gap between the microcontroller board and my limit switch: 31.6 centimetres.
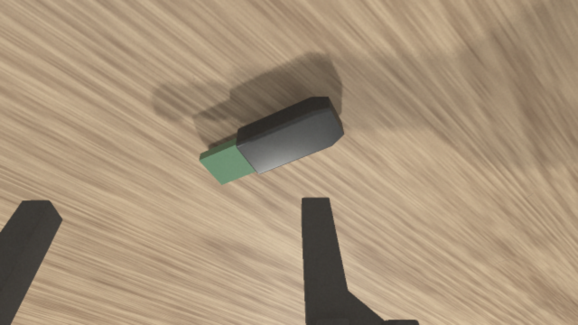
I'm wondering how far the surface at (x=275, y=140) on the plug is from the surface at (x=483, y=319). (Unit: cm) The distance is about 23.3 centimetres.
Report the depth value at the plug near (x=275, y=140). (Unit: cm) Around 14.5 centimetres.
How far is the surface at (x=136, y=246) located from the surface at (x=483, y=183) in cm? approx 17.9 centimetres
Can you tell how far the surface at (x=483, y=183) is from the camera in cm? Depth: 18.1 centimetres.
